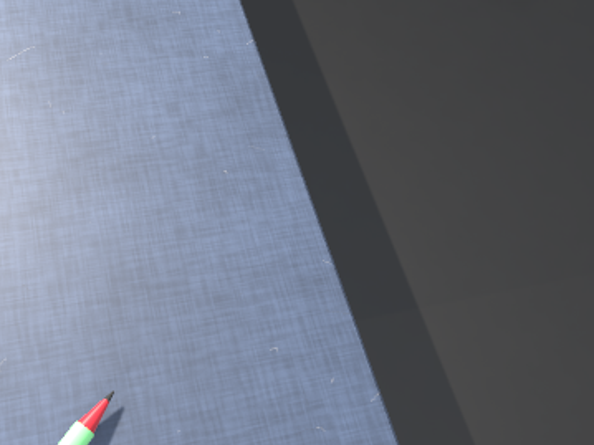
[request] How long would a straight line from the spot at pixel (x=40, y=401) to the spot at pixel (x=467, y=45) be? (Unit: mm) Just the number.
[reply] 1355
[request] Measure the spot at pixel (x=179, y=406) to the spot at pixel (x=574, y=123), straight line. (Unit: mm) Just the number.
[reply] 1296
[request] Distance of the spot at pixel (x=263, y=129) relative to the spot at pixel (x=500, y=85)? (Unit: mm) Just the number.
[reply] 1140
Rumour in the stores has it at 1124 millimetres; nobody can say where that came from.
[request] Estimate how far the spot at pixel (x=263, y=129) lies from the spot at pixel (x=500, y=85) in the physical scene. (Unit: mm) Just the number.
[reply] 1140
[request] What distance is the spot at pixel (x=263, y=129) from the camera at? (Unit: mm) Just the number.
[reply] 358
